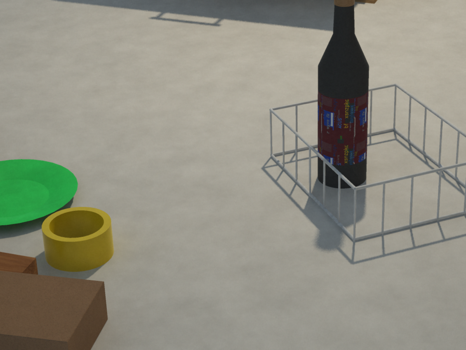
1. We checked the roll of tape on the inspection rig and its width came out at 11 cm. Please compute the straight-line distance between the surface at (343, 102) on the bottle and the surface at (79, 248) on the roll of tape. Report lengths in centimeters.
52 cm
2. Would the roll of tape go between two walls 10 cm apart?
no
